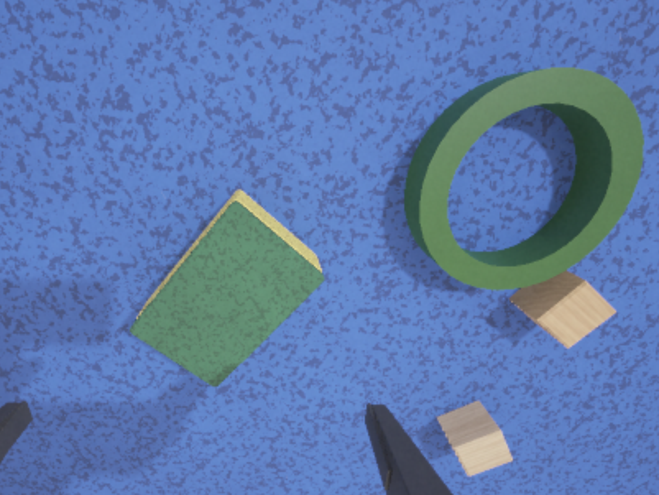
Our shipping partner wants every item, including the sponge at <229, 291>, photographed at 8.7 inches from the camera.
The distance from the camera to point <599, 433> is 12.1 inches.
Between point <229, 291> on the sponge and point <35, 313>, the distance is 5.2 inches.
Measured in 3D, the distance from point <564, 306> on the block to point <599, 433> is 6 inches.
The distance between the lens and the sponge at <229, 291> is 7.5 inches.
